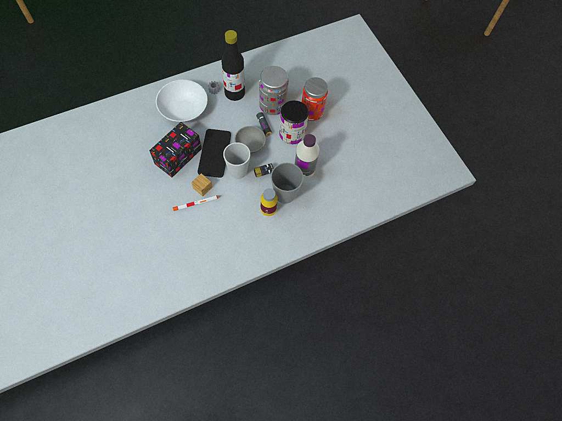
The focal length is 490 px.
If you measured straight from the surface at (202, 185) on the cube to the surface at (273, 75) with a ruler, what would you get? 0.35m
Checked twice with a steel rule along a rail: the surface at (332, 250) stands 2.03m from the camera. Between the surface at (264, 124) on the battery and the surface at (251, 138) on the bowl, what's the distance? 0.05m
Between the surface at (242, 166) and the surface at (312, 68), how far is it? 0.44m
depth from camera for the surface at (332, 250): 2.03m
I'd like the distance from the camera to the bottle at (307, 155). 1.23m
